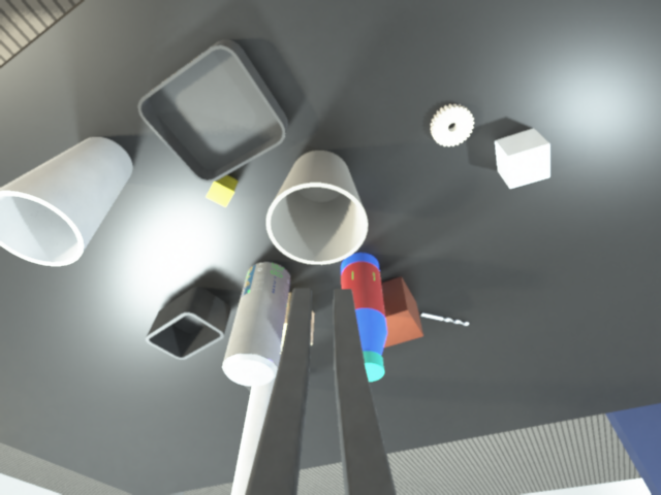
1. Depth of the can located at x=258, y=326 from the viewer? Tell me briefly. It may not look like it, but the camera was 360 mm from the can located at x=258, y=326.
Using the given value, 360 mm.
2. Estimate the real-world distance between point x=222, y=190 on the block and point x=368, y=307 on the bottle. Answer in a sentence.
It comes to 181 mm.
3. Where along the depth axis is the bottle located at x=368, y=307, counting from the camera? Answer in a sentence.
That's 362 mm.
